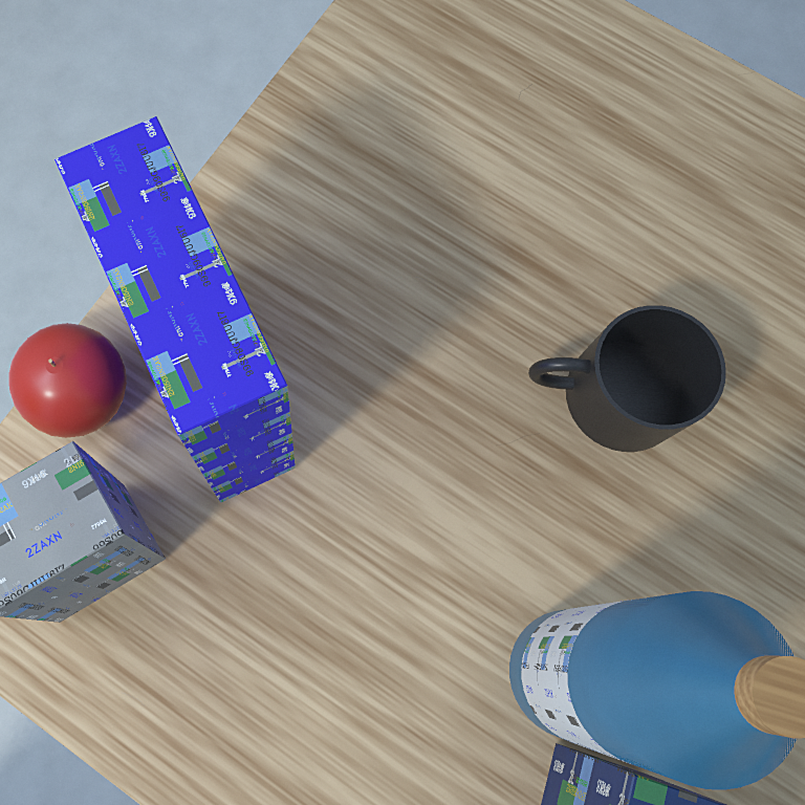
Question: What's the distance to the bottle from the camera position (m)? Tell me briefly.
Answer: The bottle has a depth from the camera of 0.403 metres.

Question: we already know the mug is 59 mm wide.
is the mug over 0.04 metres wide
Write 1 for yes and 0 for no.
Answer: 1

